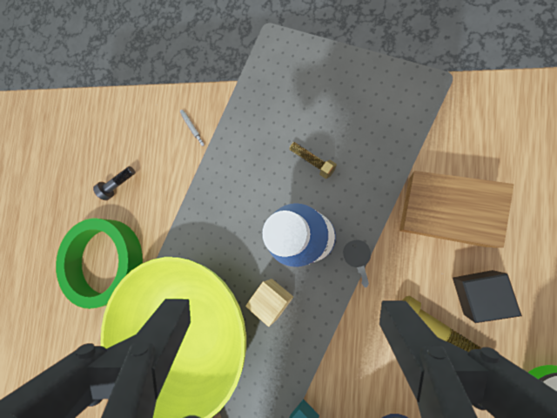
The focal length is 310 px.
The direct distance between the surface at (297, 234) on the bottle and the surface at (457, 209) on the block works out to 13.9cm.
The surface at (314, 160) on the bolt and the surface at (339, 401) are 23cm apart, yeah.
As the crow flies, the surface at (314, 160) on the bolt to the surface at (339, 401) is 23cm.
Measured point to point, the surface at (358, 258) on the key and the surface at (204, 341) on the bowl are 18.3cm apart.
